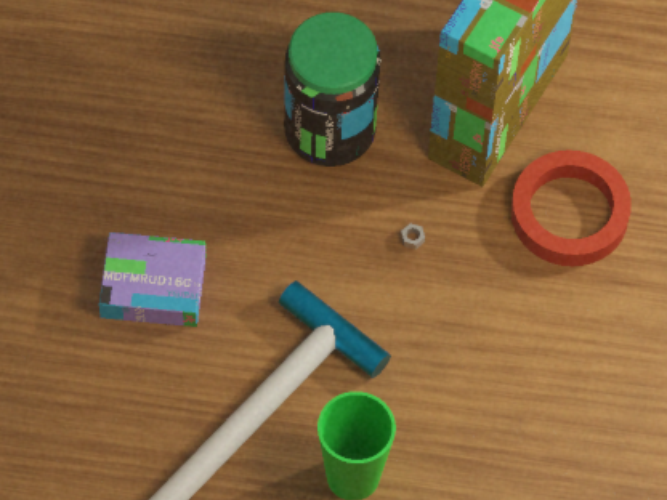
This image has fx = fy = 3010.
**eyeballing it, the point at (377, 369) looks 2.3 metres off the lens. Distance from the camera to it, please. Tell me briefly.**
The camera sees the point at (377, 369) at a depth of 2.7 metres.

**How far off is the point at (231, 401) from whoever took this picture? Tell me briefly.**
The range from the camera to the point at (231, 401) is 2.7 metres.

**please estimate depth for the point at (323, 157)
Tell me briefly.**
Measured from the camera, the point at (323, 157) is 2.8 metres away.

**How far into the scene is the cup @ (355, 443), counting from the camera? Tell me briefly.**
The distance from the camera to the cup @ (355, 443) is 2.6 metres.

